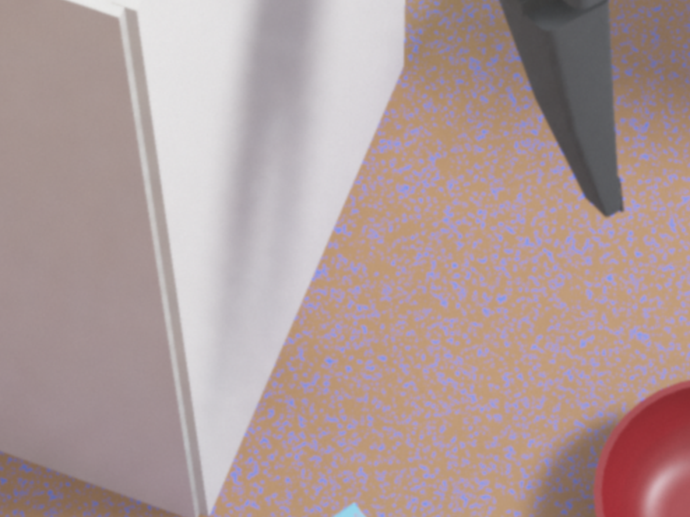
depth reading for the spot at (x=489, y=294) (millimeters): 1230
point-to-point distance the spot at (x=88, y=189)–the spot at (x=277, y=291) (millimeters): 238
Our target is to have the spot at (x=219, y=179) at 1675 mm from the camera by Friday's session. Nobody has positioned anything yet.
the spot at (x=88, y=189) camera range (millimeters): 940
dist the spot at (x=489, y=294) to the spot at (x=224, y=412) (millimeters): 144
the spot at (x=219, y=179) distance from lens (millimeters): 1003
